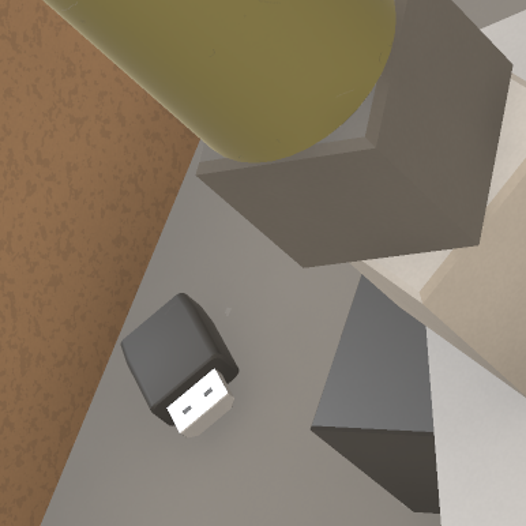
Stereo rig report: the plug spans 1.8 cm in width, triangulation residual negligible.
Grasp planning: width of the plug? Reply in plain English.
1.8 cm wide.
